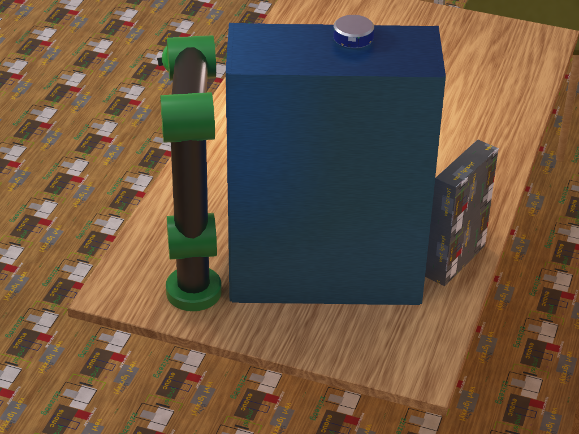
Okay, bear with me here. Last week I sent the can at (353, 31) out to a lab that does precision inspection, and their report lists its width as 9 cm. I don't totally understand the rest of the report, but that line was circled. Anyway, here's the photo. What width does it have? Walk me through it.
Actual size = 9.0 cm (as stated)
Answer: 9.0 cm
